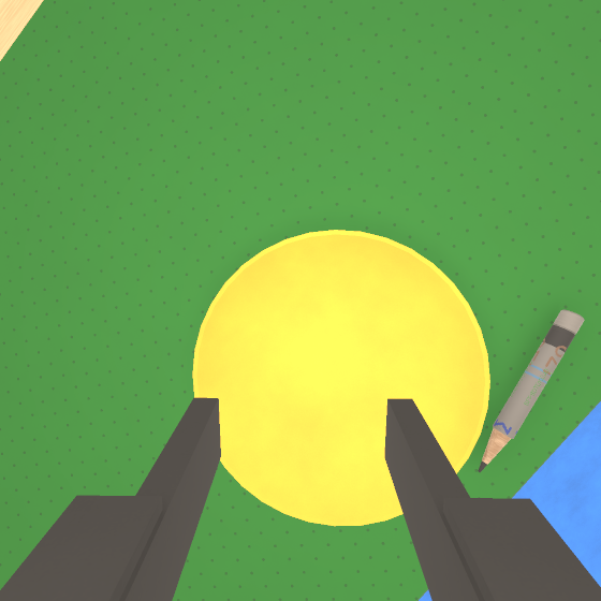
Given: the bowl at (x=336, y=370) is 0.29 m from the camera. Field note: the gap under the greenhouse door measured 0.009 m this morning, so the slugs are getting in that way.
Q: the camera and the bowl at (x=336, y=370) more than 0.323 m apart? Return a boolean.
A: False
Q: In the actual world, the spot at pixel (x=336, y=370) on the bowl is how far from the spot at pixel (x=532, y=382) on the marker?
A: 0.129 m.
